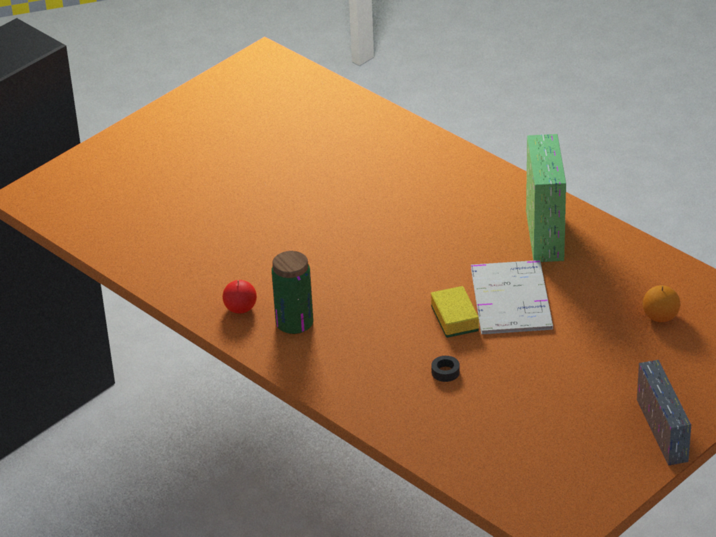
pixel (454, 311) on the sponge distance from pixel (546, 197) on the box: 0.29 m.
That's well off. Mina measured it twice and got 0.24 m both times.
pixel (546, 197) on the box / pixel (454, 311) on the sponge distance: 0.24 m.
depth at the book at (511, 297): 3.5 m.
